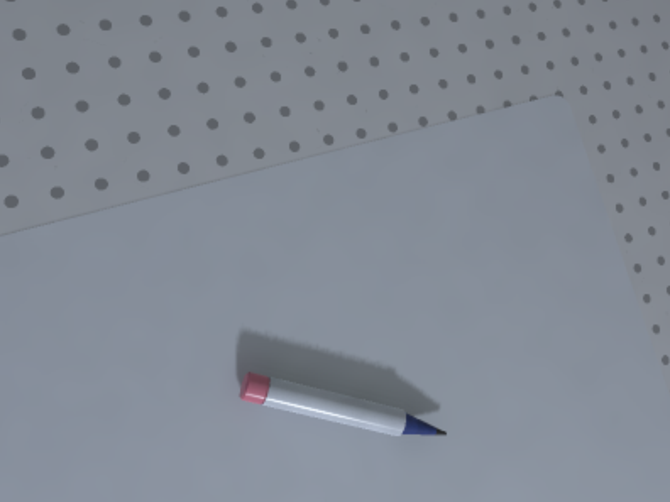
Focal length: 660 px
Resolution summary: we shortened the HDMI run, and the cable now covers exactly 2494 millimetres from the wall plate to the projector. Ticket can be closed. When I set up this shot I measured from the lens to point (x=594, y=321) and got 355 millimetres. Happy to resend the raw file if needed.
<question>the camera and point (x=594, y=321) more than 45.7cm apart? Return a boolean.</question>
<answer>false</answer>
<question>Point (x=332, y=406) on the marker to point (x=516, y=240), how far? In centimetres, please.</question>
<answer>13.2cm</answer>
